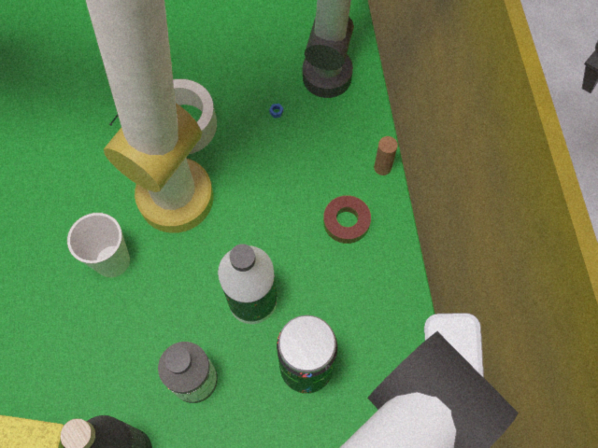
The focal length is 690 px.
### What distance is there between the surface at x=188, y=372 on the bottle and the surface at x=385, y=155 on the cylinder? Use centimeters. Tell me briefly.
About 41.3 centimetres apart.

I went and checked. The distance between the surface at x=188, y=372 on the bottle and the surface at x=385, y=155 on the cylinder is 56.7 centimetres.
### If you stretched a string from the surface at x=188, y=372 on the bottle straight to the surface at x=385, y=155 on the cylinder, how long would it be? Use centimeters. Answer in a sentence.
I get 56.7 centimetres.

